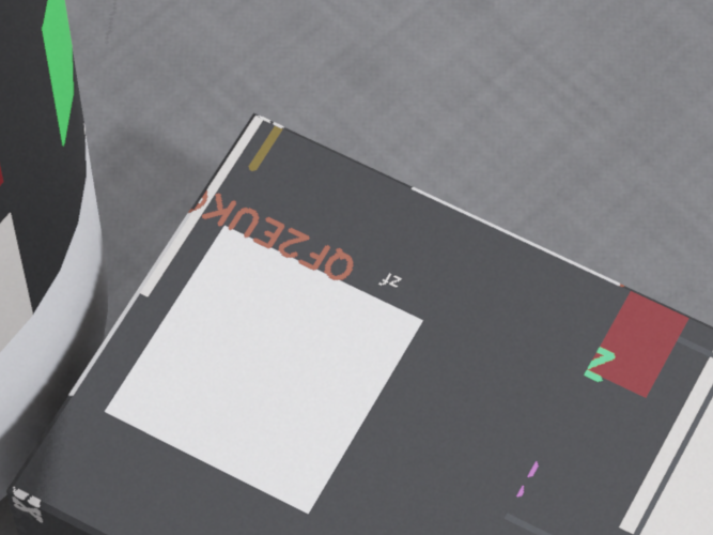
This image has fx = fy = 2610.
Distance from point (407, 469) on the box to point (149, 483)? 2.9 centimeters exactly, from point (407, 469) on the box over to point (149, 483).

Using the given value, 2.9 centimeters.

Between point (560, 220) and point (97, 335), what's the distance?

Straight line: 6.1 centimeters.

